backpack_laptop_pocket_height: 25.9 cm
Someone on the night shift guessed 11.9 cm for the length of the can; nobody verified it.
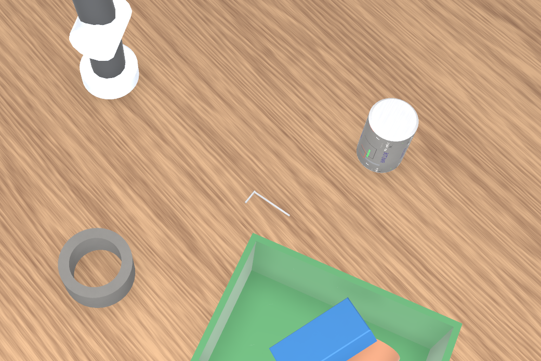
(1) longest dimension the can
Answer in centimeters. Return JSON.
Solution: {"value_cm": 12.3}
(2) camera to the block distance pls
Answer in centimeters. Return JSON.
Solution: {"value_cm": 103}
